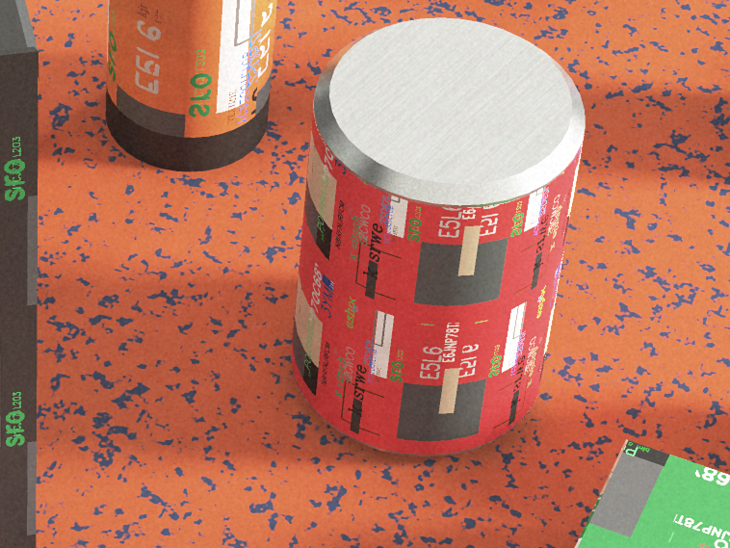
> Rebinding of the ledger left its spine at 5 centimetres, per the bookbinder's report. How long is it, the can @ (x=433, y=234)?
approx. 12.6 centimetres
